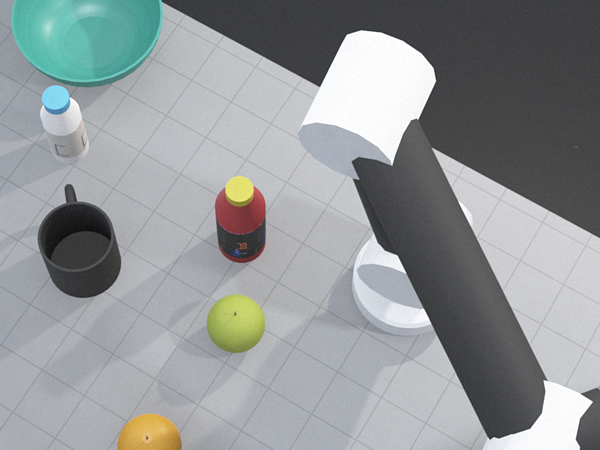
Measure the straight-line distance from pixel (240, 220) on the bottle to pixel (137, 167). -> The distance is about 0.2 m.
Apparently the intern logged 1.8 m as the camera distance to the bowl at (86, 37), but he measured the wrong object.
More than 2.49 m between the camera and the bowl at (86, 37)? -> No
